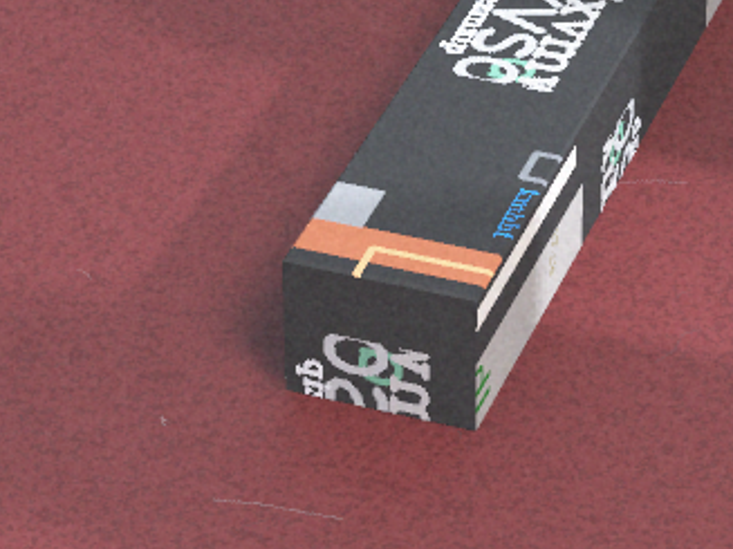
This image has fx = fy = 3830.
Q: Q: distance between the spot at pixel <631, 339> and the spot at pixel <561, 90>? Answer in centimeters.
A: 6.2 centimeters
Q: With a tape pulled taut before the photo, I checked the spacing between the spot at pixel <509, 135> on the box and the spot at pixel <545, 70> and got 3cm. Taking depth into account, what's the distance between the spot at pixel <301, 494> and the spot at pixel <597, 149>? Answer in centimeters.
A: 12.8 centimeters
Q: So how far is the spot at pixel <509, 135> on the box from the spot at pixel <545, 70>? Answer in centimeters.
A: 3 centimeters
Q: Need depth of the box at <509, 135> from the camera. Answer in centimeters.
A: 89.9 centimeters
